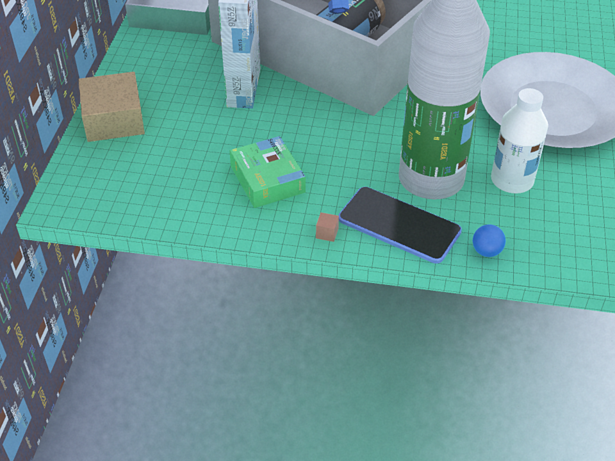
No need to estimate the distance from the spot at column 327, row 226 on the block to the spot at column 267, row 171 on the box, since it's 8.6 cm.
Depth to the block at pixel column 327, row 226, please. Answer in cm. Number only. 83
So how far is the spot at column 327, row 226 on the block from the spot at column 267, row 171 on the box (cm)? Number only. 8.6
